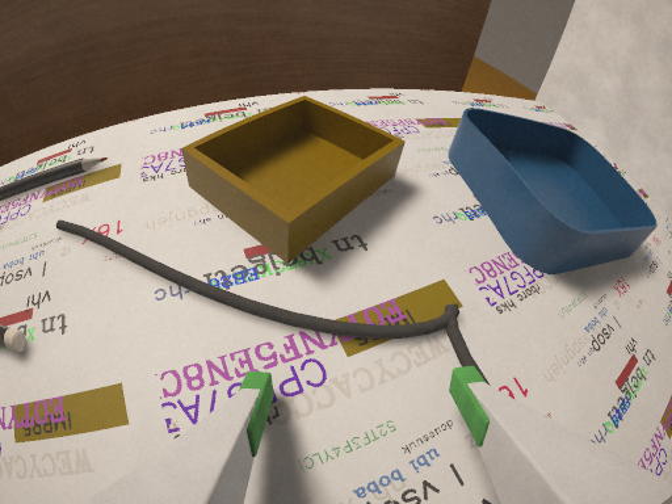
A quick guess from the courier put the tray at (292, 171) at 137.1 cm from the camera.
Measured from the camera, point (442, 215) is 20.2 cm away.
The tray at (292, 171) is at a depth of 20.6 cm.
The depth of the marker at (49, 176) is 17 cm.
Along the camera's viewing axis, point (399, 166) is 23.2 cm out.
